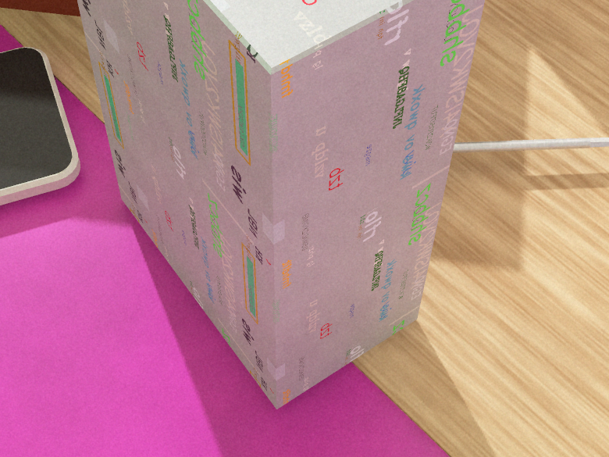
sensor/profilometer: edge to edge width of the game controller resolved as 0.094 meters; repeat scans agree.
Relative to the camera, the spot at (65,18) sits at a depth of 0.438 meters.
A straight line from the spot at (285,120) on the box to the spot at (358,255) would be 0.081 meters long.
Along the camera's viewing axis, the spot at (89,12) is 0.3 meters out.
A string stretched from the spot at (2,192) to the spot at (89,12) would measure 0.106 meters.
